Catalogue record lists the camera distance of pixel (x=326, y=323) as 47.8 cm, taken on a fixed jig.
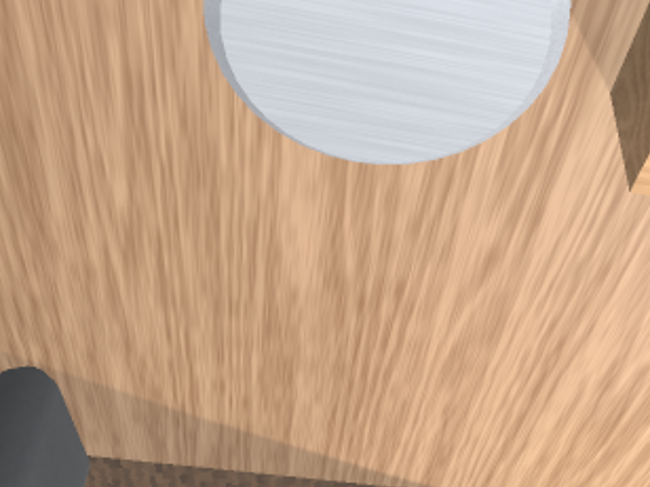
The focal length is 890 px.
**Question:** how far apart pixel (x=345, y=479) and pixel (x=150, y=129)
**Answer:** Measured point to point, pixel (x=345, y=479) and pixel (x=150, y=129) are 31.7 cm apart.

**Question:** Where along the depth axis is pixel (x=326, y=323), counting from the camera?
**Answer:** In camera coordinates, pixel (x=326, y=323) has a depth of 47.8 cm.

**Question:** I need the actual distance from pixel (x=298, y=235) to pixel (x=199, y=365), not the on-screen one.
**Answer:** Between pixel (x=298, y=235) and pixel (x=199, y=365), the distance is 13.1 cm.

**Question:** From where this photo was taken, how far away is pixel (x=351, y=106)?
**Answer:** Measured from the camera, pixel (x=351, y=106) is 21.5 cm away.

